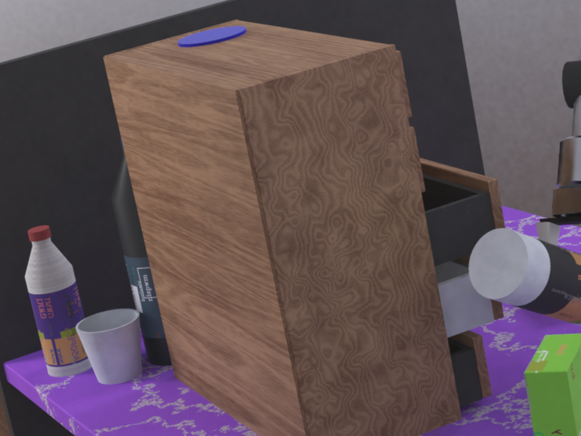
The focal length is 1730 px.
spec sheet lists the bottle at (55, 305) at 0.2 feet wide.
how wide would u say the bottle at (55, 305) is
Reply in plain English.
0.2 feet

